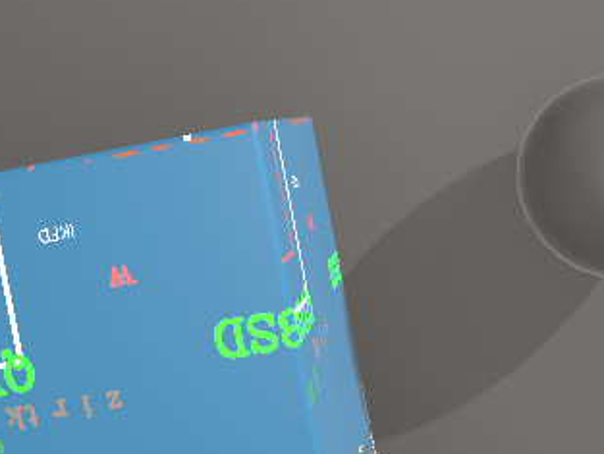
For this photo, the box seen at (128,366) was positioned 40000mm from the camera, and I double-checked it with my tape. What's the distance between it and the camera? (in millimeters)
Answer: About 174mm, going by the photo. Is 40000mm a typo?
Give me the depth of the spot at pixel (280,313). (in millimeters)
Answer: approximately 170mm
